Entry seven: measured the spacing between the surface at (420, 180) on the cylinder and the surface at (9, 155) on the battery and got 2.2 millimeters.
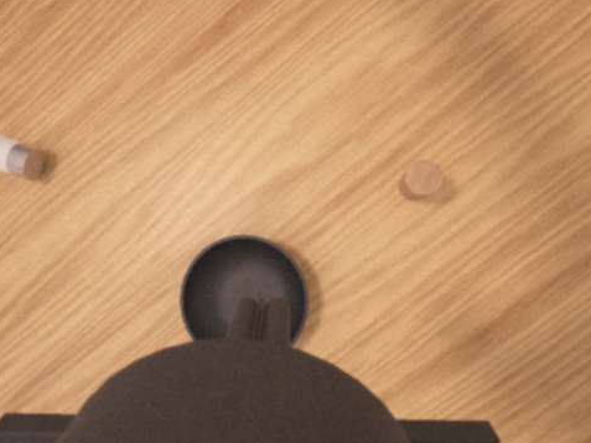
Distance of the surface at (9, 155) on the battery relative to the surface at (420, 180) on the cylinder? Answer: It looks closer to 369 millimeters, so I'd double-check that 2.2 millimeters.
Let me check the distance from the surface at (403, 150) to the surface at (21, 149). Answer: 352 millimeters
